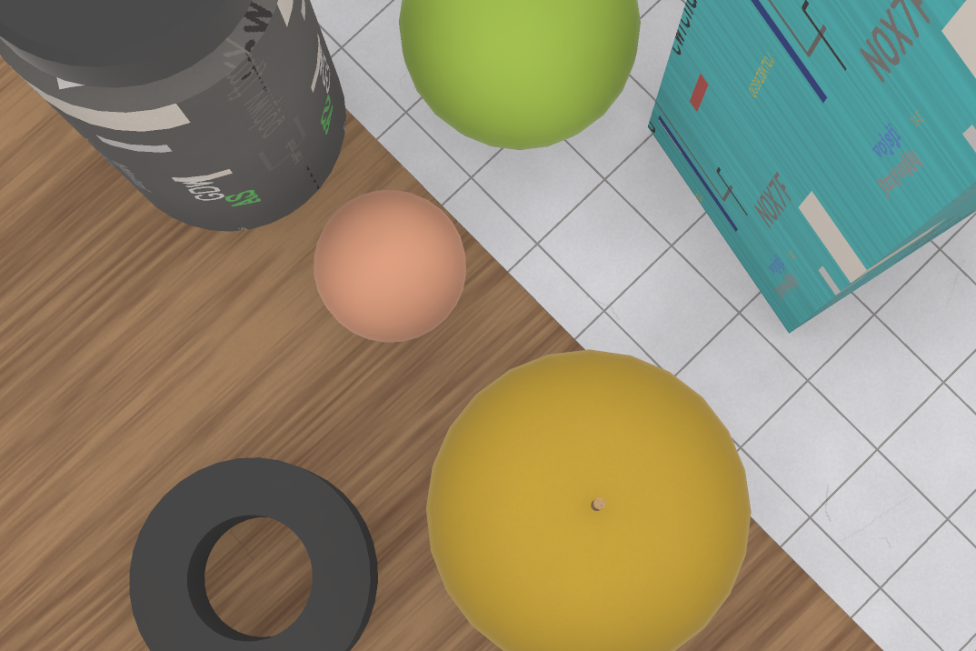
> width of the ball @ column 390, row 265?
My estimate is 3.9 cm.
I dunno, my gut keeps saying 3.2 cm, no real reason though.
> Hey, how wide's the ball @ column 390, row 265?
Approximately 3.9 cm.
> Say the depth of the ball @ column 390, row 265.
It's roughly 32.5 cm from the lens.
